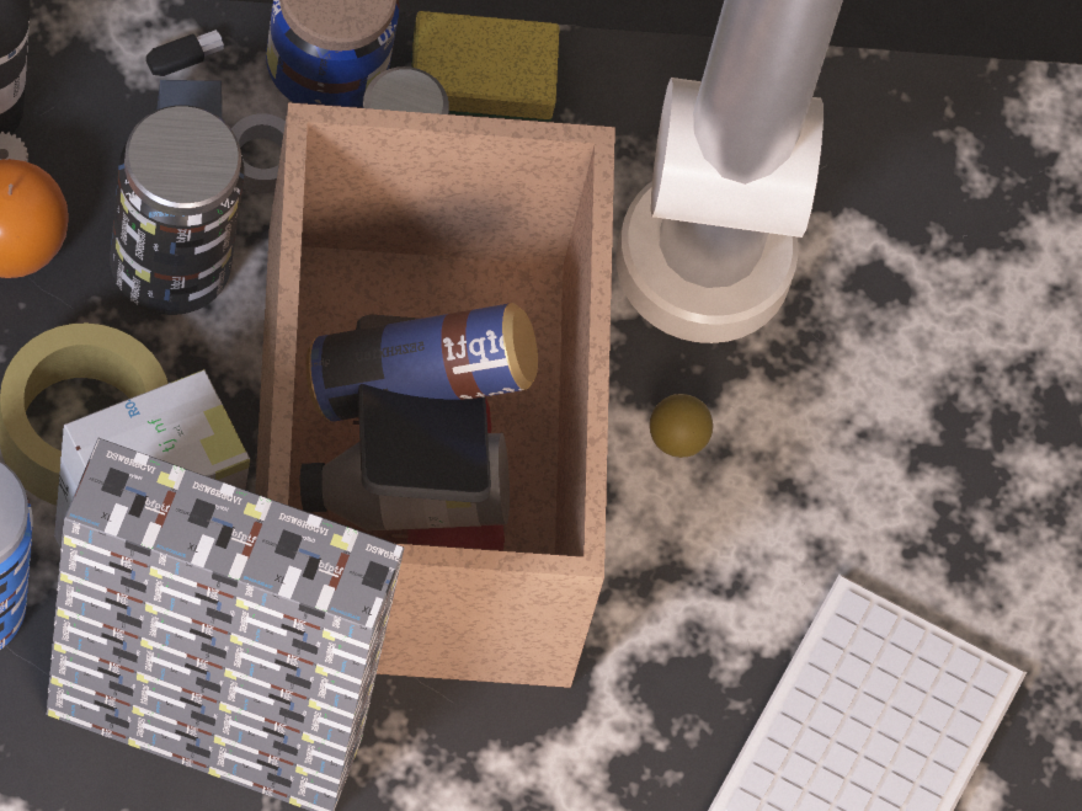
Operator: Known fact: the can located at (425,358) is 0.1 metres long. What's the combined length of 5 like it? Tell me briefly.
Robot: It works out to 0.5 metres.
